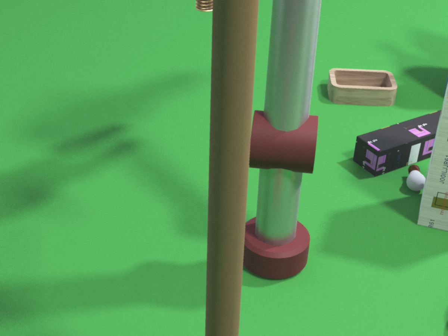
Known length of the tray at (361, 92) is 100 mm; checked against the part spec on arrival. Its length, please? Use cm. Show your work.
Physical span ≈ 10.0 cm (from the question)
So the length is 10.0 cm.
